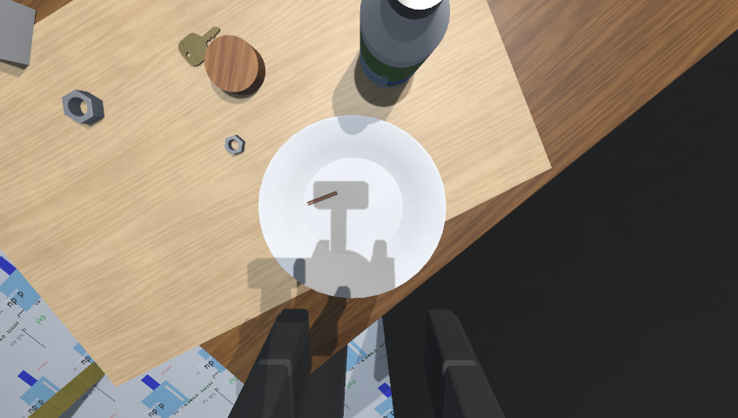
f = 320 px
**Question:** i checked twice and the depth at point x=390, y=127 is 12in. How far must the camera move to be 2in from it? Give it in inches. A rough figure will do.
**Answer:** 10

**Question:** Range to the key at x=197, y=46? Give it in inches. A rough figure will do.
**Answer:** 12

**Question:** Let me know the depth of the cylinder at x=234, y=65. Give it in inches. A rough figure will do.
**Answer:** 11

